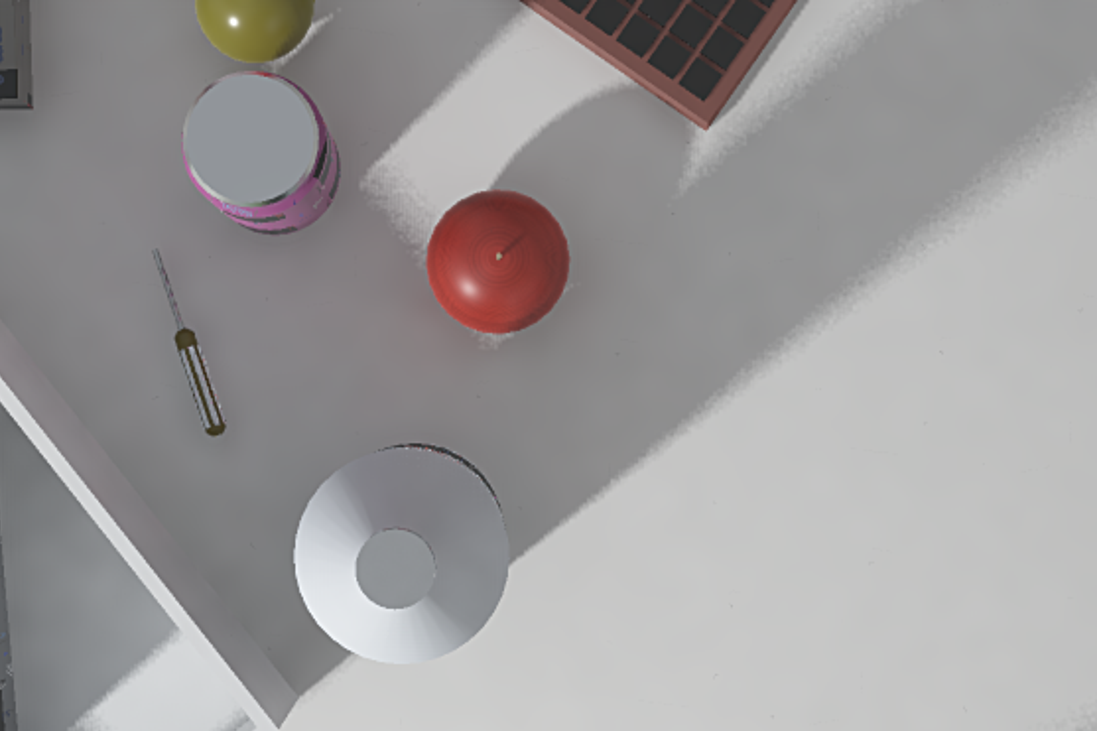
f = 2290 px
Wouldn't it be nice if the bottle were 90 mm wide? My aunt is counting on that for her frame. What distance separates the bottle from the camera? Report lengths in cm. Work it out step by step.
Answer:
Actual span ≈ 8.7 cm
Edges: (300, 590), (504, 522)
Span in the image = √((504 - 300)² + (590 - 522)²) = 215 px
Distance = focal length · actual span / span in the image = 2290 · 8.7 / 215 = 92.7 cm
